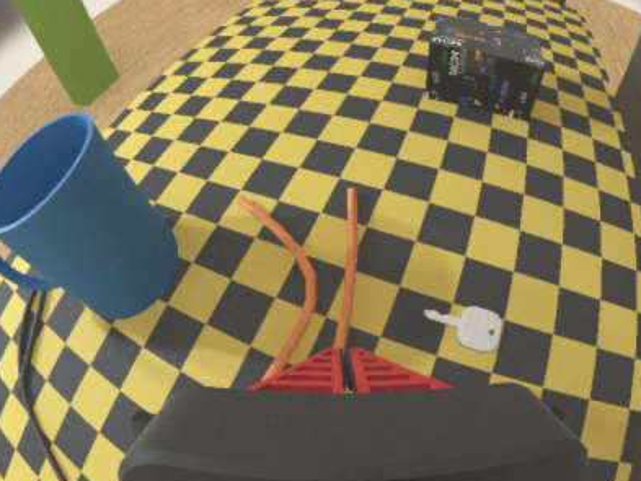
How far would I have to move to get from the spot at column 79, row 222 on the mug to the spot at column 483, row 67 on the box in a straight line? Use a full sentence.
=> Measured point to point, the spot at column 79, row 222 on the mug and the spot at column 483, row 67 on the box are 308mm apart.
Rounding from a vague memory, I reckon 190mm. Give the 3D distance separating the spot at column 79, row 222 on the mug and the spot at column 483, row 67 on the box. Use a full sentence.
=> Taking depth into account, the spot at column 79, row 222 on the mug and the spot at column 483, row 67 on the box are 308mm apart.
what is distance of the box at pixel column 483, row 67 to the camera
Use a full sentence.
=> The box at pixel column 483, row 67 is at a depth of 255mm.
